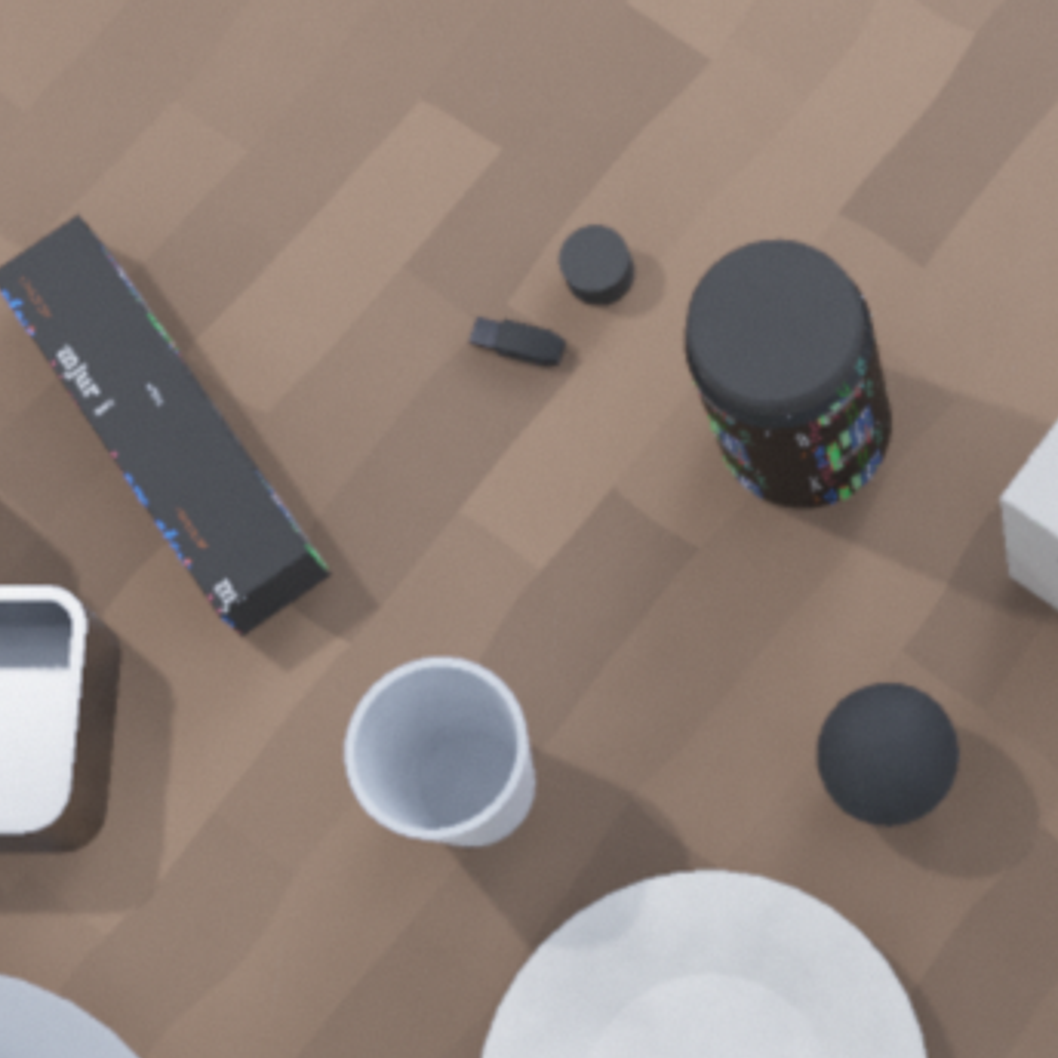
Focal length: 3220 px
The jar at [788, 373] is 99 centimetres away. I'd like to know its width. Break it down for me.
Depth ≈ 99.0 cm, as given
Endpoints: (706, 406), (876, 341)
Size in the image = √((876 - 706)² + (406 - 341)²) = 182 px
Physical size = depth · size in the image / focal length = 99.0 · 182 / 3220 = 5.6 cm
